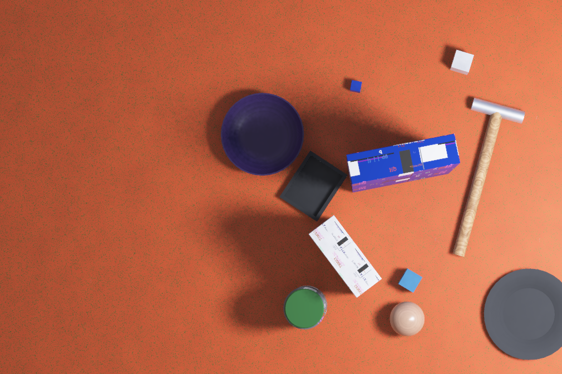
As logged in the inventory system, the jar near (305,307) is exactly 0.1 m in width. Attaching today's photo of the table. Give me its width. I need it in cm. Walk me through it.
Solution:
True size: about 10.0 cm (from the question)
There's nothing to calculate: the width is 10.0 cm.
